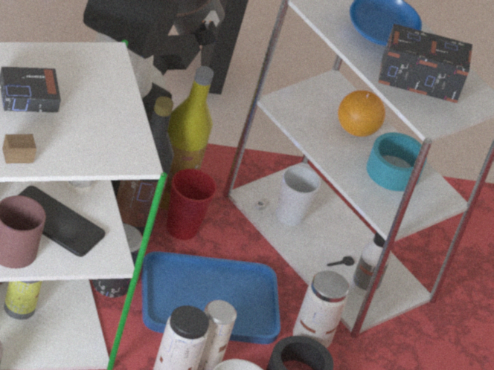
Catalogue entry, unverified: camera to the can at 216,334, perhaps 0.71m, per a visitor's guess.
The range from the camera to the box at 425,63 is 3.99m.
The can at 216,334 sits 4.1m from the camera.
